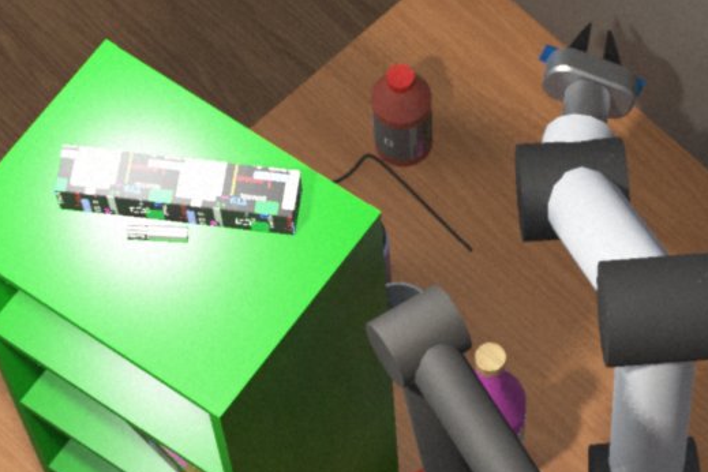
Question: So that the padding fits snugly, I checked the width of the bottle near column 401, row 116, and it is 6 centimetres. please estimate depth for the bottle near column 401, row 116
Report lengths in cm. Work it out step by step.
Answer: Actual size ≈ 6.0 cm (as stated)
Endpoints: (373, 115), (431, 115)
Apparent size = 431 − 373 = 58 px
Focal length ≈ 2520 px
Depth = focal length × actual size ÷ apparent size = 2520 × 6.0 ÷ 58 = 260.7 cm
